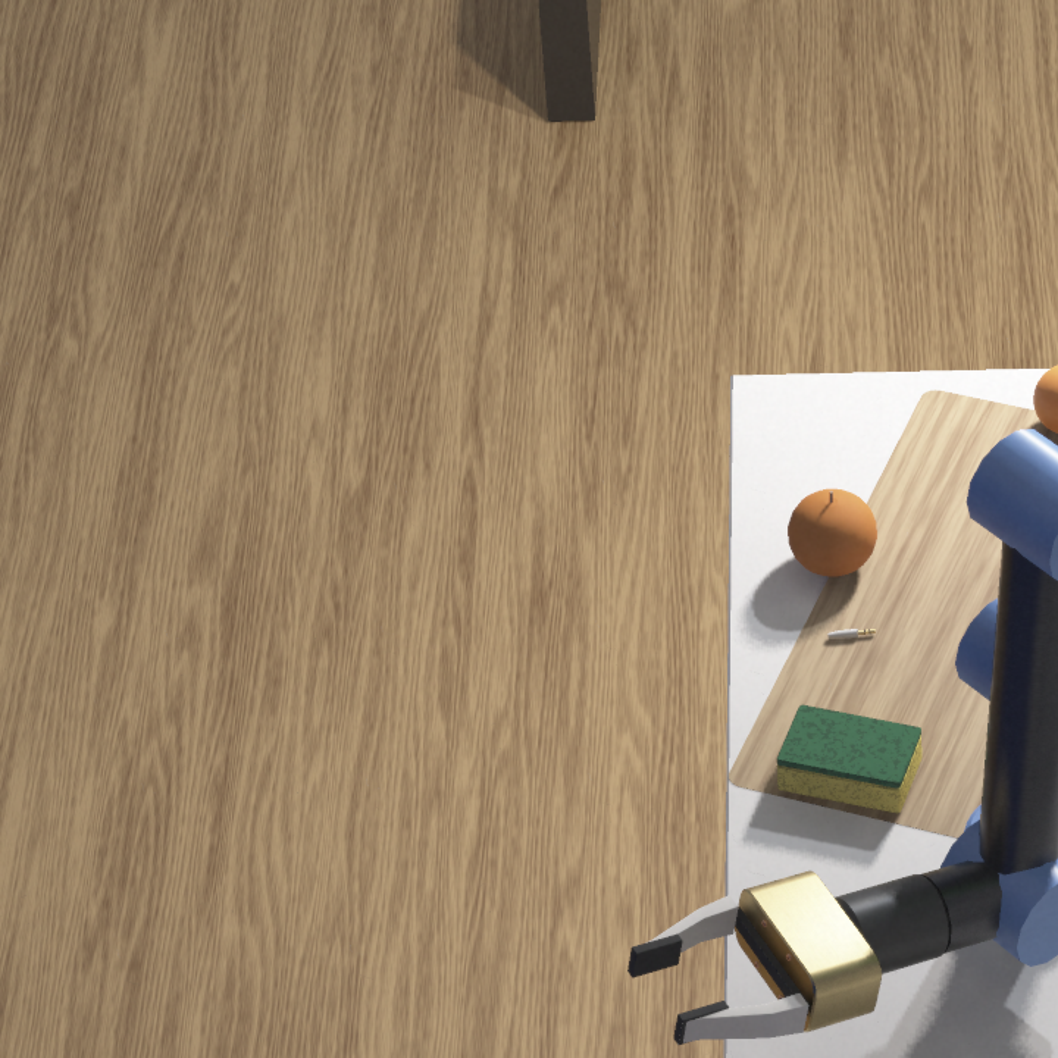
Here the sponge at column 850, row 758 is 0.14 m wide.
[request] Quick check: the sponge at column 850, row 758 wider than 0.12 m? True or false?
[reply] True.
